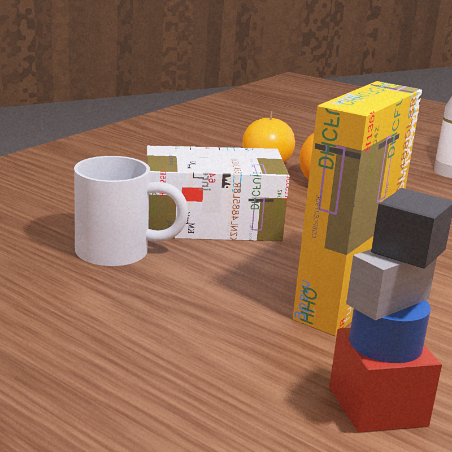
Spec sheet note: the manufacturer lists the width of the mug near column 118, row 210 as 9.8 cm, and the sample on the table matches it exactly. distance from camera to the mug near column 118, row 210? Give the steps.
Actual span: about 9.8 cm (from the question)
Edge pixels: (74, 211), (187, 210)
Apparent span = sqrt((187 - 74)^2 + (211 - 210)^2) = 113 px
Focal length: about 810 px
Depth = focal length * actual span / apparent span = 810 * 9.8 / 113 = 70.2 cm
